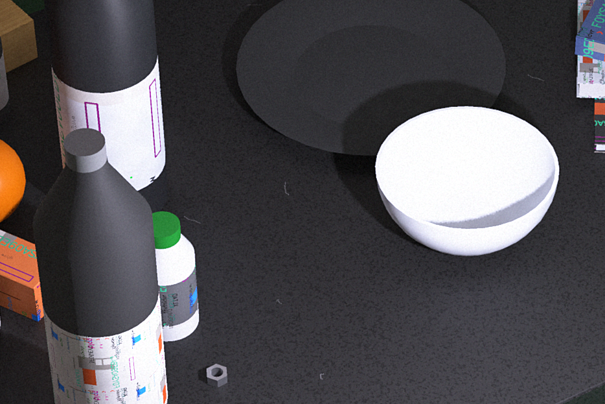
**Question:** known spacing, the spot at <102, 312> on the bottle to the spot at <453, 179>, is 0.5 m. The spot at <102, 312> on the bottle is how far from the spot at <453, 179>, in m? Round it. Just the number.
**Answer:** 0.5

